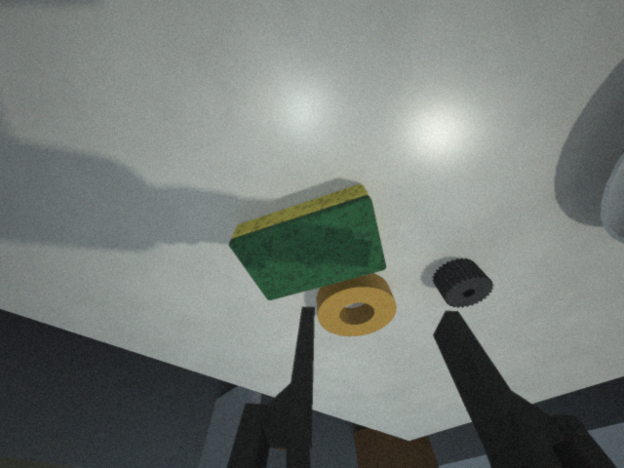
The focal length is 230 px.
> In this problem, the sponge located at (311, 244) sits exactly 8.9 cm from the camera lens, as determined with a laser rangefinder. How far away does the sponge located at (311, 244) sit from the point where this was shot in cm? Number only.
8.9
